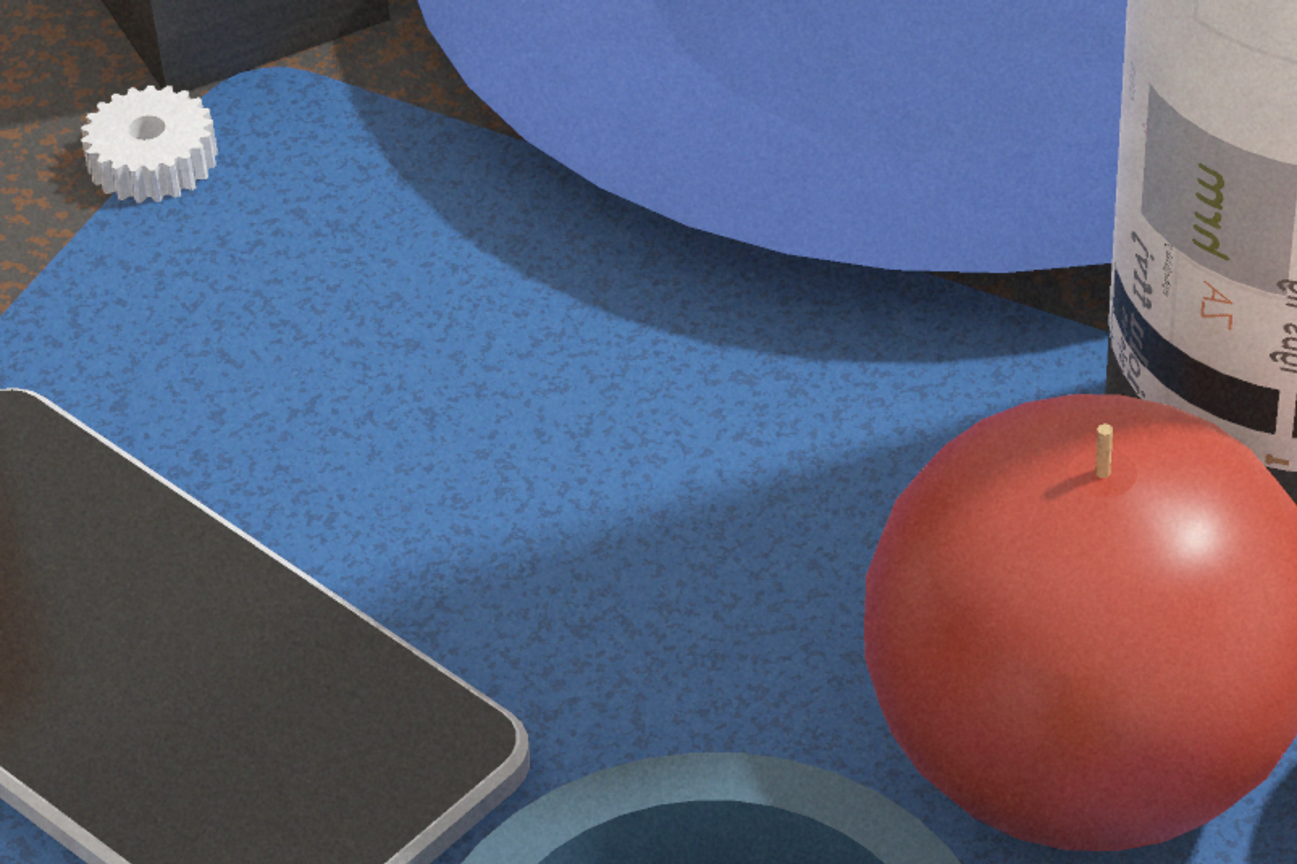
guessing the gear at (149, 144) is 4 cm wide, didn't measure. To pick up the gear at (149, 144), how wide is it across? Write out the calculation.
Depth ~ 80.5 cm
Edges: (84, 154), (213, 133)
Apparent size = sqrt((213 - 84)**2 + (154 - 133)**2) = 131 px
Focal length ~ 3880 px
True size = depth * apparent size / focal length = 80.5 * 131 / 3880 = 2.7 cm
